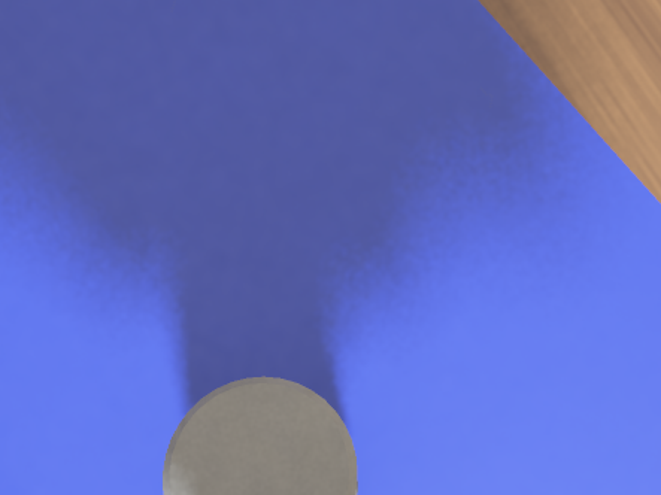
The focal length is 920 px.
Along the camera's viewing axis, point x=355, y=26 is 19 centimeters out.
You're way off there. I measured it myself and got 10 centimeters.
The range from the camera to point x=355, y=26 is 10 centimeters.
